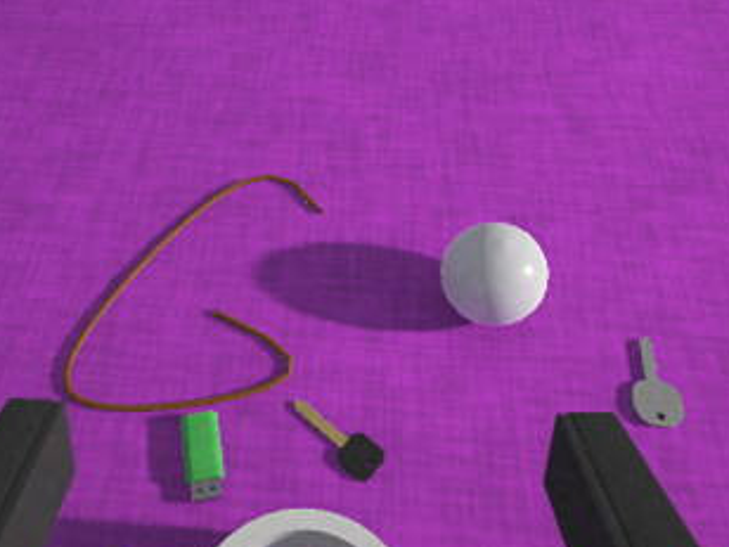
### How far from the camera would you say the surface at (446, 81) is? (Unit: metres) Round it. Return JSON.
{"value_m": 0.53}

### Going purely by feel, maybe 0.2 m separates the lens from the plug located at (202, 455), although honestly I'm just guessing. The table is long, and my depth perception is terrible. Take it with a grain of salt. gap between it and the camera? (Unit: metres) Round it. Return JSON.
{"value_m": 0.36}

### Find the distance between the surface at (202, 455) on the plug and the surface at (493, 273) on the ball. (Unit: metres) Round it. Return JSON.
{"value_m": 0.17}

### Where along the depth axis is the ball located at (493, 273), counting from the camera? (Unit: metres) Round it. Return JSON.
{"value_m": 0.38}

